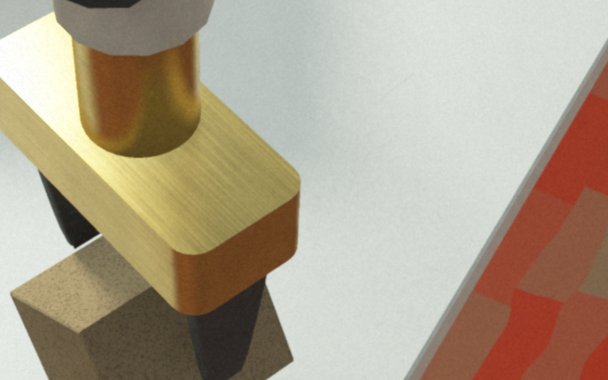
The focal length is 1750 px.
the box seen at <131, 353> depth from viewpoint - 731 millimeters
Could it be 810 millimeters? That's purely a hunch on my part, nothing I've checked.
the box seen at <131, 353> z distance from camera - 731 millimeters
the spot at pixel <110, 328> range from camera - 723 millimeters
